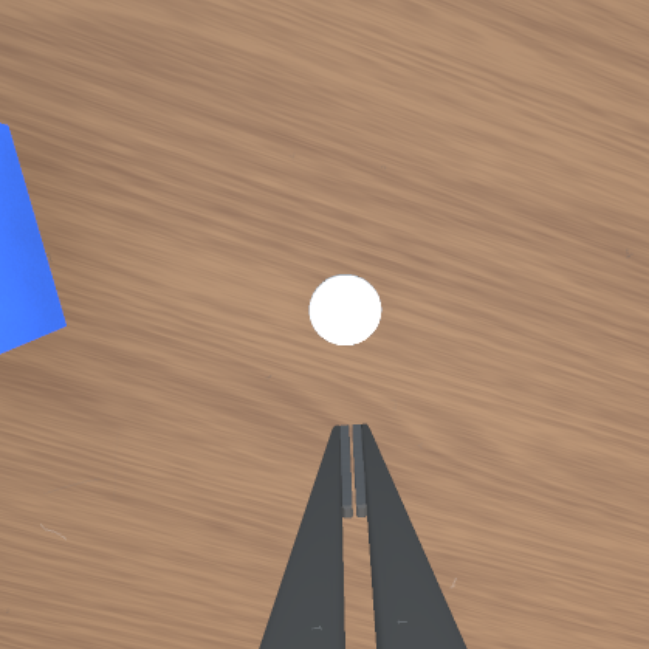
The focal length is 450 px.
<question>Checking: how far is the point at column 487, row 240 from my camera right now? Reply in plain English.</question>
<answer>Maybe 13.1 centimeters.</answer>
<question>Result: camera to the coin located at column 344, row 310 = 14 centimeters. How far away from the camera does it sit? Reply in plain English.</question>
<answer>Depth: 14 centimeters.</answer>
